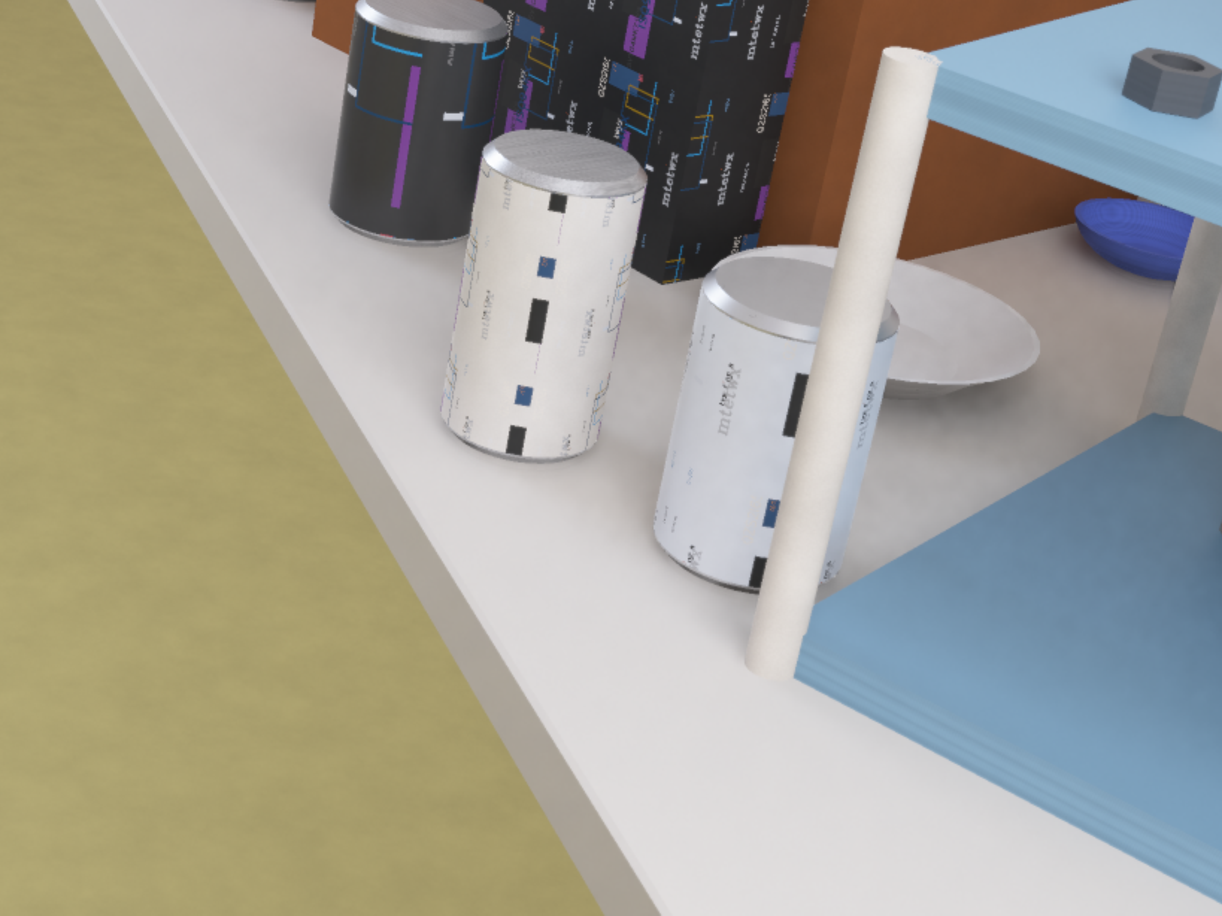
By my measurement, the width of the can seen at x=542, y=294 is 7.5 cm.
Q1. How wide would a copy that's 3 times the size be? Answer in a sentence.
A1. That comes to 22.5 cm.

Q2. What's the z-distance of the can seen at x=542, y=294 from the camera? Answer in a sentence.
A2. The distance between the lens and the can seen at x=542, y=294 is 109.8 cm.

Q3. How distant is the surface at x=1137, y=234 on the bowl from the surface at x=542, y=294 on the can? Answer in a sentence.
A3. A string stretched from the surface at x=542, y=294 on the can to the surface at x=1137, y=234 on the bowl would measure 61.9 cm.

